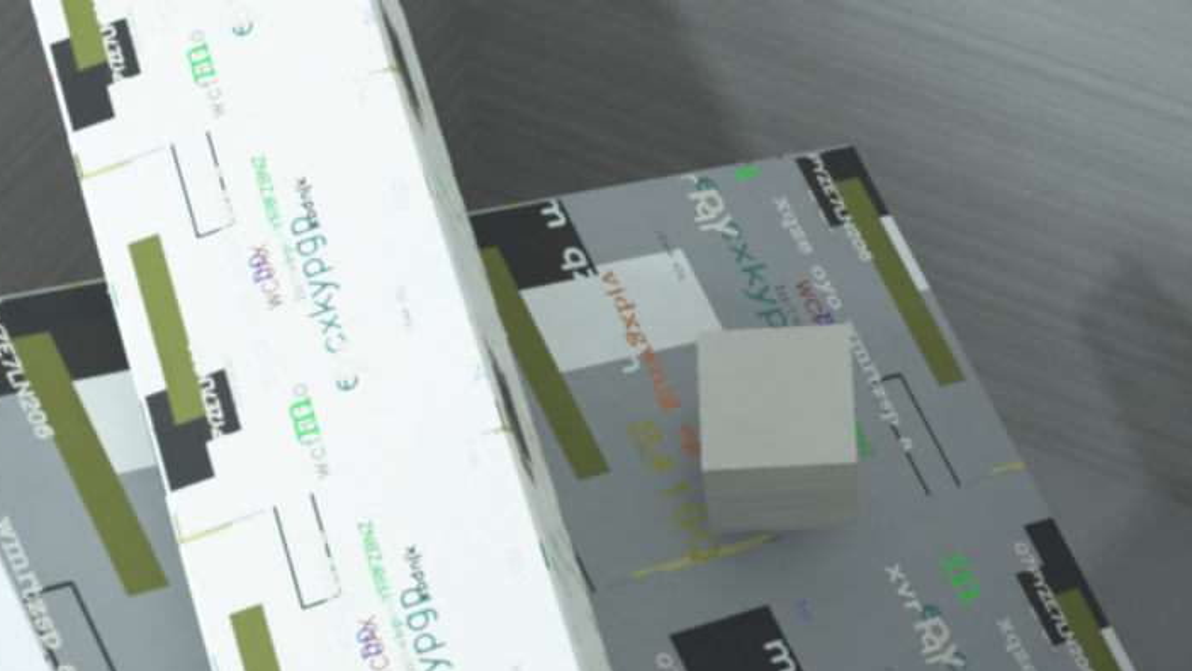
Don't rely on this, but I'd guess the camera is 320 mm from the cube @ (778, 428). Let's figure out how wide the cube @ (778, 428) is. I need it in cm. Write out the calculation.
Distance ≈ 48.6 cm
Endpoints: (701, 432), (854, 424)
Size in pixels = √((854 - 701)² + (432 - 424)²) = 153 px
Focal length ≈ 3230 px
True size = distance · size in pixels / focal length = 48.6 · 153 / 3230 = 2.3 cm
